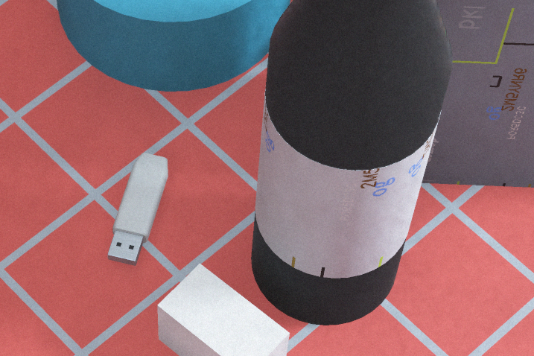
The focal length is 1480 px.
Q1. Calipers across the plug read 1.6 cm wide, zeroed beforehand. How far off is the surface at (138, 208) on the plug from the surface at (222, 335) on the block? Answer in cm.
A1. 8.6 cm

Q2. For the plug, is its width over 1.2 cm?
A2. Yep

